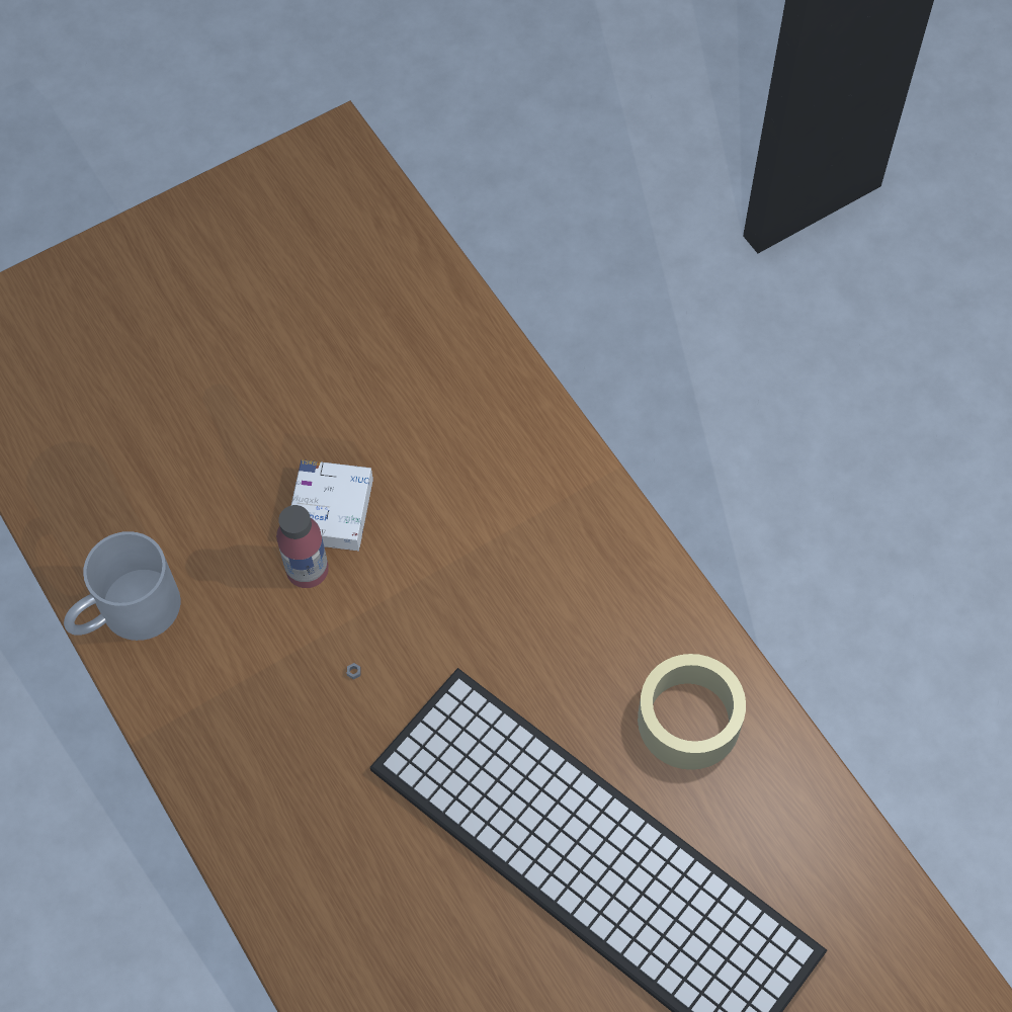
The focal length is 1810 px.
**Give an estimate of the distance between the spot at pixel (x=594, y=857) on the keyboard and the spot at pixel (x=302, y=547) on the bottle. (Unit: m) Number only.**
0.4

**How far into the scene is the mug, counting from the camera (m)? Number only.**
1.81

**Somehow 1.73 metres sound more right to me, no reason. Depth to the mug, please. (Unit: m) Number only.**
1.81

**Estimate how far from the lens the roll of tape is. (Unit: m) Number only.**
1.74

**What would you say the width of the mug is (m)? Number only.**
0.09

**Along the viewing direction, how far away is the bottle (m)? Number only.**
1.74

